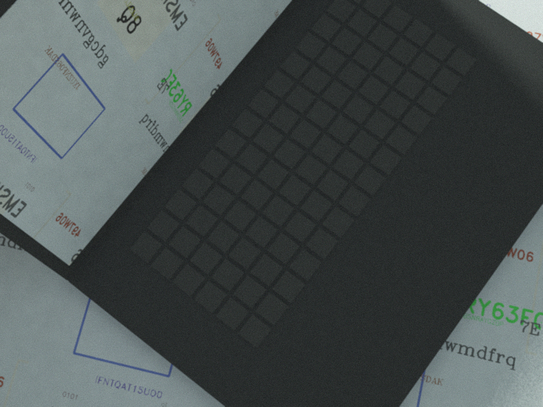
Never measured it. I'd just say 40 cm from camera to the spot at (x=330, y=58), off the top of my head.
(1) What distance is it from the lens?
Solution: That's 60 cm.
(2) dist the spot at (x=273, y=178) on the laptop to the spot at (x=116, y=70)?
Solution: Around 14.5 cm, point to point.
